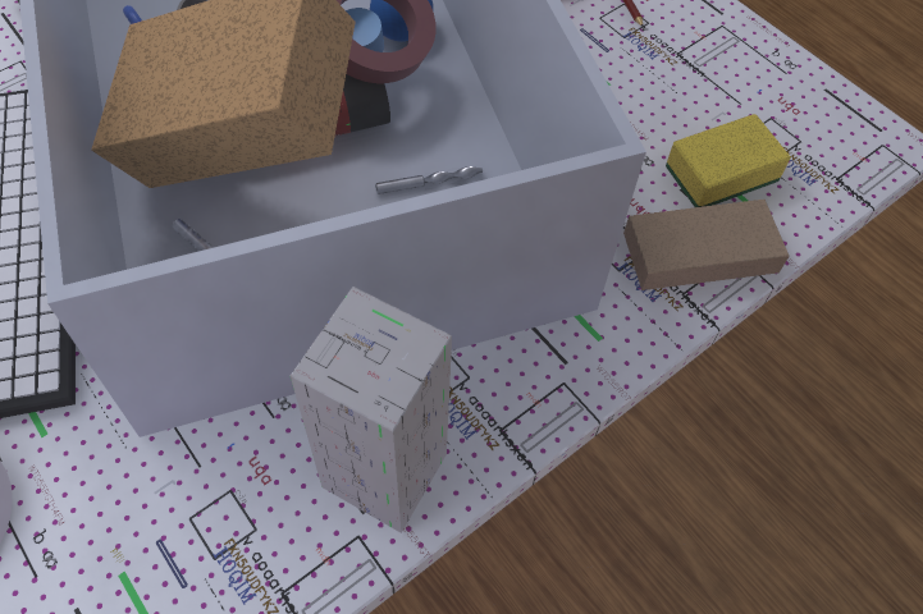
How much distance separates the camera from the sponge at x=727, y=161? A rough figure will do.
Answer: 0.86 m
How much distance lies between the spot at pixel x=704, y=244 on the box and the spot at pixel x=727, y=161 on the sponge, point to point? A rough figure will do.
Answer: 0.09 m
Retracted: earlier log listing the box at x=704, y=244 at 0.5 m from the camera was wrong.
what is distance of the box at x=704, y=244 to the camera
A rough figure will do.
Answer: 0.82 m
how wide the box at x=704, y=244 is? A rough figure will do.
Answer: 0.07 m
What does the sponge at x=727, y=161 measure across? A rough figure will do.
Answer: 0.07 m
